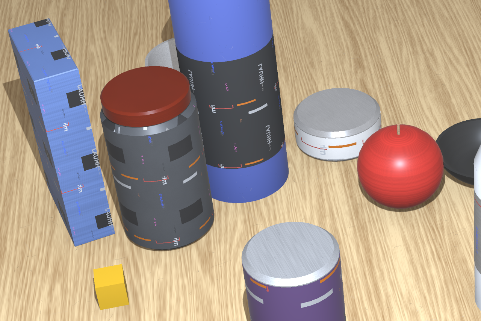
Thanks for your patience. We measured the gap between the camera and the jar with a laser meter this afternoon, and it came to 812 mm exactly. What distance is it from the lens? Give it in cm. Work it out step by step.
Depth = 81.2 cm, as given
Answer: 81.2 cm
